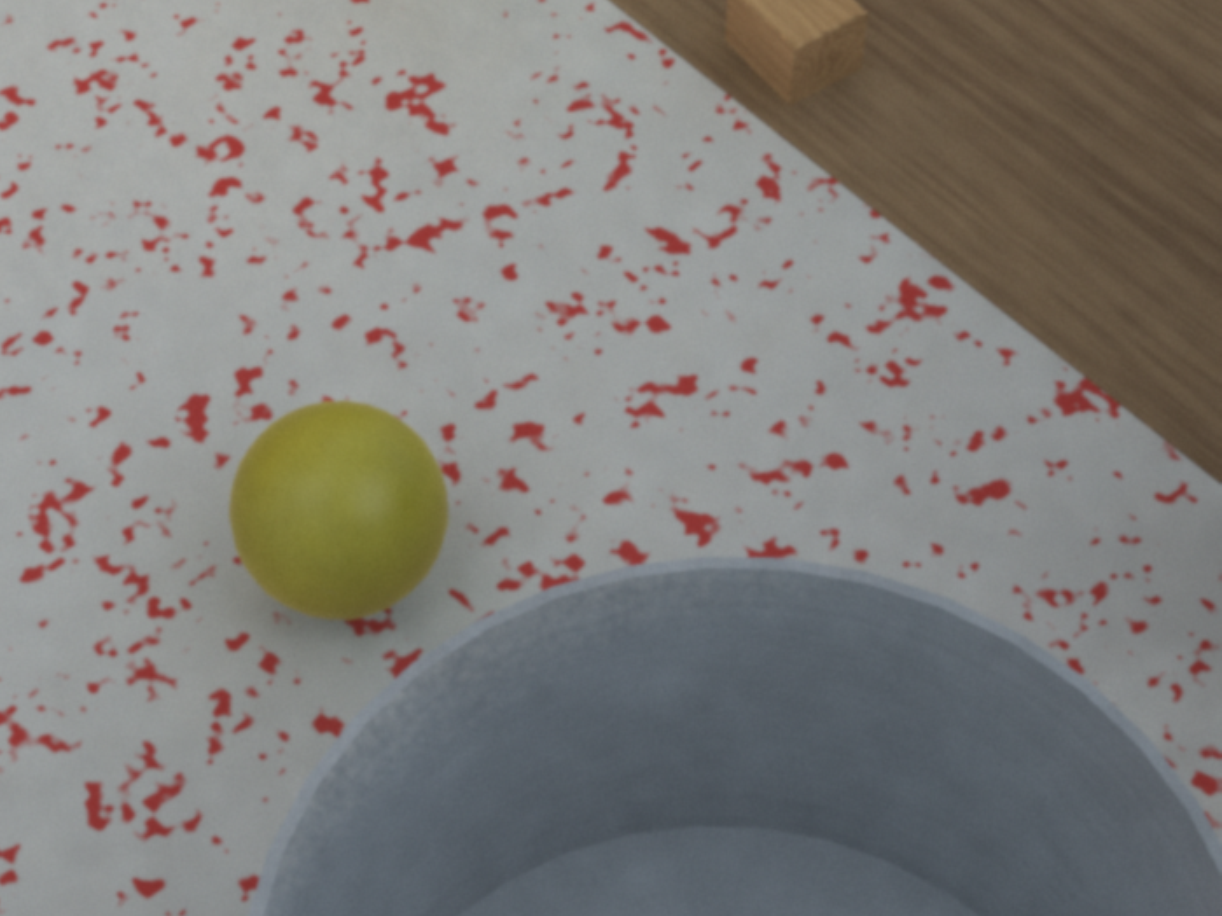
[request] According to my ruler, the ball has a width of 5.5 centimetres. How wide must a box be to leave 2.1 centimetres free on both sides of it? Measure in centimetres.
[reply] 9.7
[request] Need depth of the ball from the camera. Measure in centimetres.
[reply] 66.5
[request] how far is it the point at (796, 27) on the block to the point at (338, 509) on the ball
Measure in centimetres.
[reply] 23.1
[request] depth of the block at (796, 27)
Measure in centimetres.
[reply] 79.8
